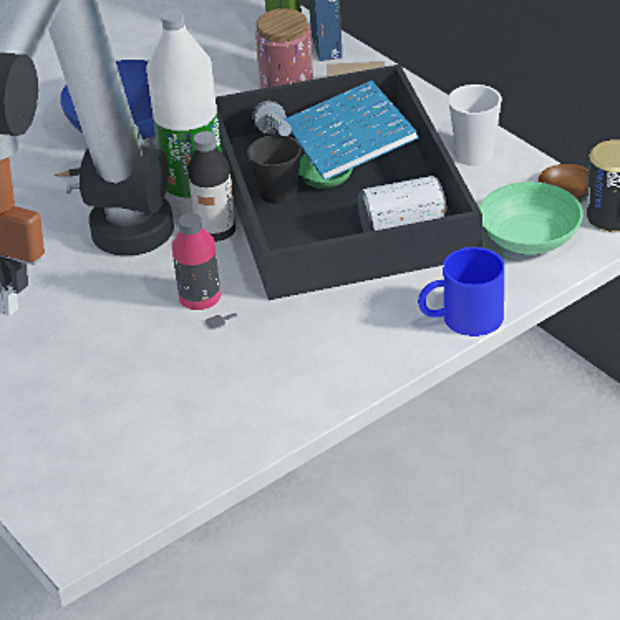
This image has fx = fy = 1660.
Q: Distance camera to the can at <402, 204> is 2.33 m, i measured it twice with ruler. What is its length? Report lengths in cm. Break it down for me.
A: Depth = 233.0 cm (your figure)
Opposite edges: (358, 211), (443, 195)
Size in the image = √((443 - 358)² + (211 - 195)²) = 86 px
Real size = depth · size in the image / focal length = 233.0 · 86 / 1660 = 12.1 cm
